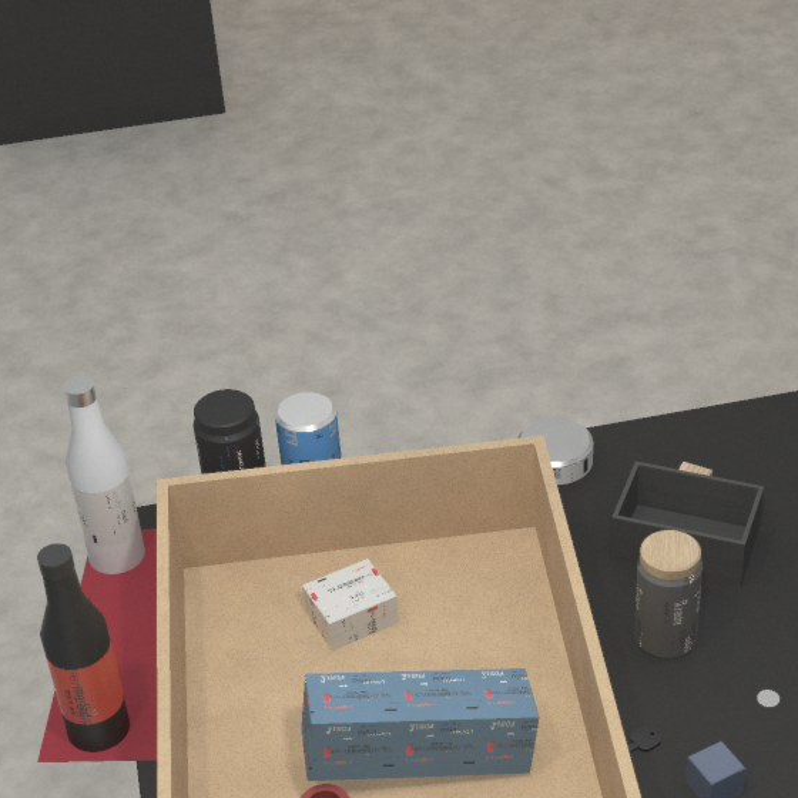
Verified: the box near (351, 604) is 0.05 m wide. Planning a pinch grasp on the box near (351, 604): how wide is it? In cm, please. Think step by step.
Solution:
Real size ≈ 5.0 cm, as given
No estimate is needed, so the answer is 5.0 cm.
